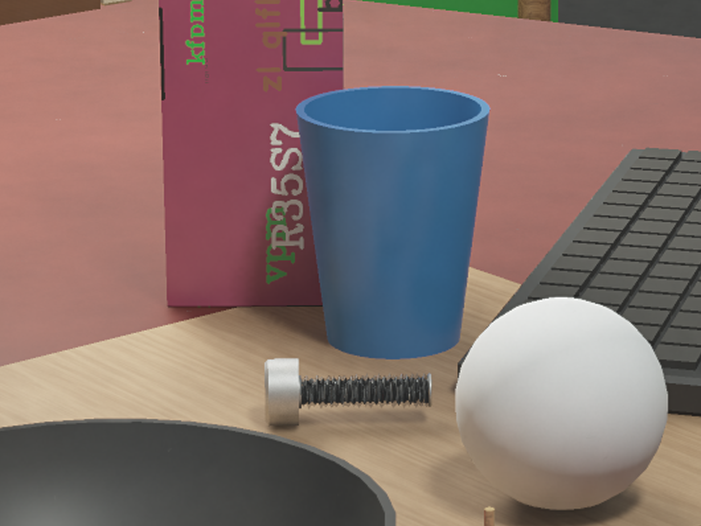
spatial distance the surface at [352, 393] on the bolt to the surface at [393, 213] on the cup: 8 centimetres
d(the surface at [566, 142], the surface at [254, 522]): 54.6 centimetres
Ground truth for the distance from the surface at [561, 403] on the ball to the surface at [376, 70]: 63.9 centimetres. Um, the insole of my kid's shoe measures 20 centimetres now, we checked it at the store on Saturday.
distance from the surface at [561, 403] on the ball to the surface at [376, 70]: 63.9 centimetres
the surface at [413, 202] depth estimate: 101.5 centimetres
